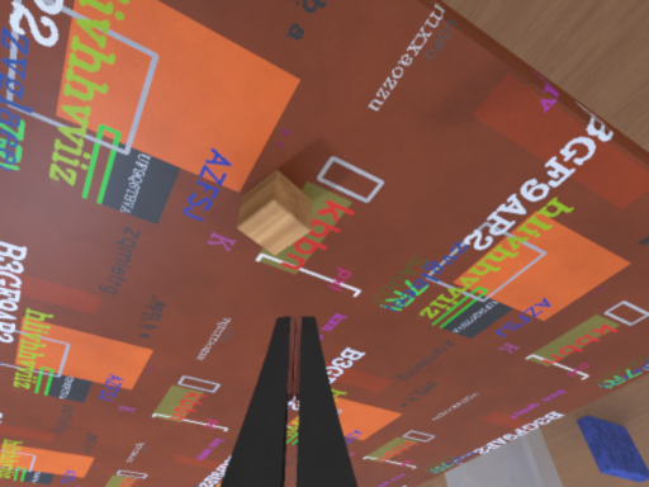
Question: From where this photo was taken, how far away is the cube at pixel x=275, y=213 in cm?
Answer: 16.8

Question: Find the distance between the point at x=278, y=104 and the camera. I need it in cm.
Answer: 16

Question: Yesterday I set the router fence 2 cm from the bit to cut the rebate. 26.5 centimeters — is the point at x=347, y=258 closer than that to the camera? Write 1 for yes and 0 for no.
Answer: 1

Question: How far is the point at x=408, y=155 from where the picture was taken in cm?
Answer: 17.7

